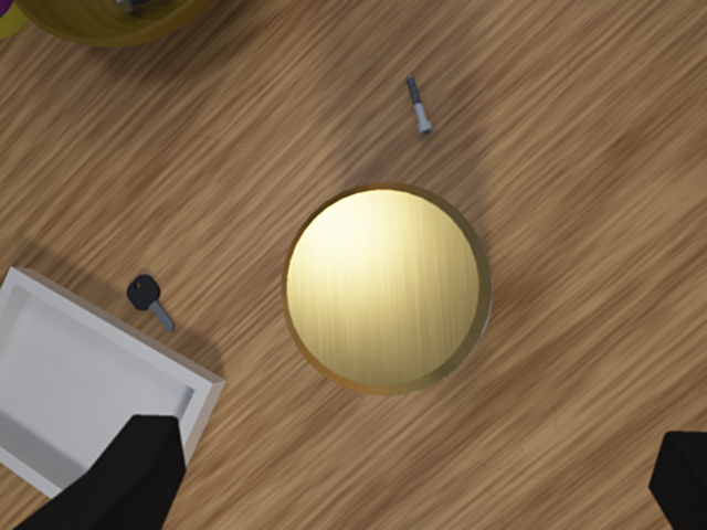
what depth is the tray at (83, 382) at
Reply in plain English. 33.2 cm or so.
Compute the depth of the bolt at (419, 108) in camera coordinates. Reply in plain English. Roughly 29.3 cm from the viewpoint.
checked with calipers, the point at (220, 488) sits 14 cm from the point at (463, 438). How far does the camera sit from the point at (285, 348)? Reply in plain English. The depth is 30.6 cm.
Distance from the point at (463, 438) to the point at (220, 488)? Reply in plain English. Straight line: 14 cm.
